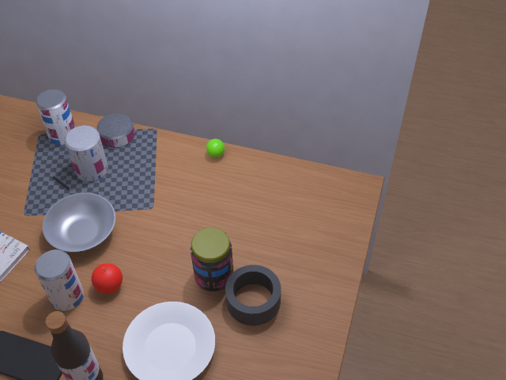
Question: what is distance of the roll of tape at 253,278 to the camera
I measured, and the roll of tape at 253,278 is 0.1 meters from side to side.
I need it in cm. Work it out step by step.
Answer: True size ≈ 10.0 cm (as stated)
Edges: (225, 294), (280, 294)
Size in the image = 280 − 225 = 55 px
Focal length ≈ 670 px
Depth = focal length × true size ÷ size in the image = 670 × 10.0 ÷ 55 = 121.8 cm
